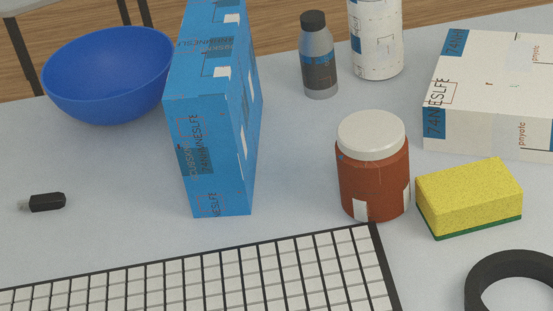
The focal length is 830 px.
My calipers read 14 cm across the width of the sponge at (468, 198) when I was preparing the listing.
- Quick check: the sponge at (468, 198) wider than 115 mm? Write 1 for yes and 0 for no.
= 1
